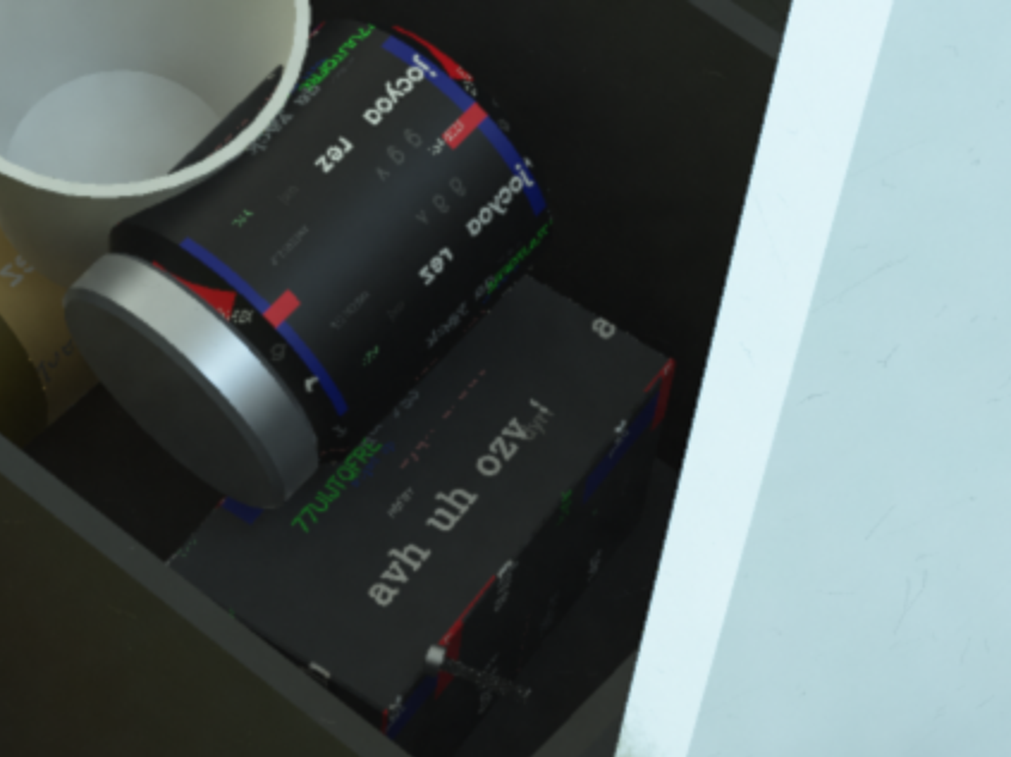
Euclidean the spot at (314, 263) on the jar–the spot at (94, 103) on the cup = 0.13 metres
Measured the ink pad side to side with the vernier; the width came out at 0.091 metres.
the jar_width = 0.07 metres
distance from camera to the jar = 0.73 metres
